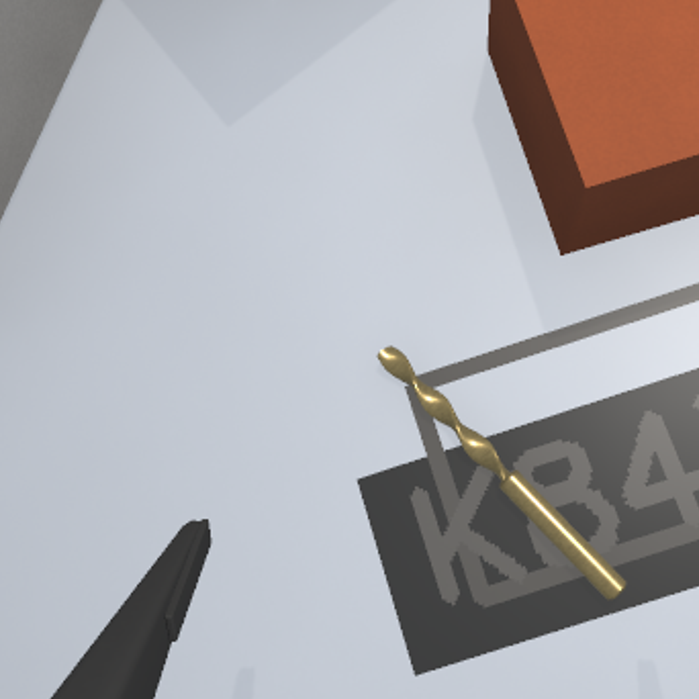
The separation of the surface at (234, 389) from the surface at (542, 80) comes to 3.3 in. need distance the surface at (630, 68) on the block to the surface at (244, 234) ~3.3 in.
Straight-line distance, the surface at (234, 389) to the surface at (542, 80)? 3.3 in.
